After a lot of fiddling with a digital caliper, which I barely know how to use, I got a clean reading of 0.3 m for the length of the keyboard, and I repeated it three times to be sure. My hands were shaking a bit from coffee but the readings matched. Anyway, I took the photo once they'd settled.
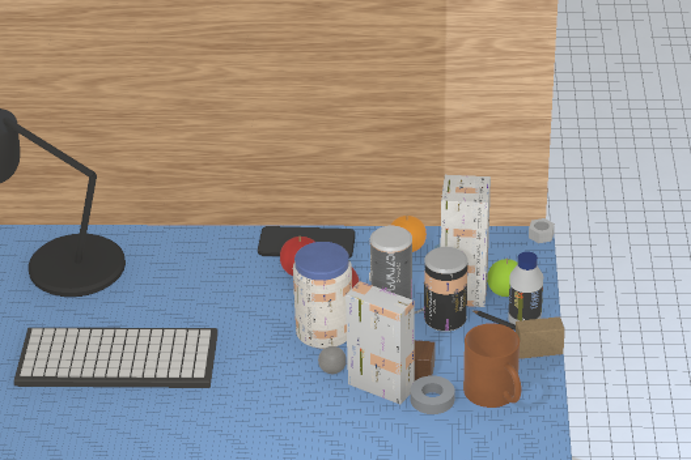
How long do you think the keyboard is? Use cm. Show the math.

True size = 30.0 cm (from the question)
No estimate is needed, so the answer is 30.0 cm.
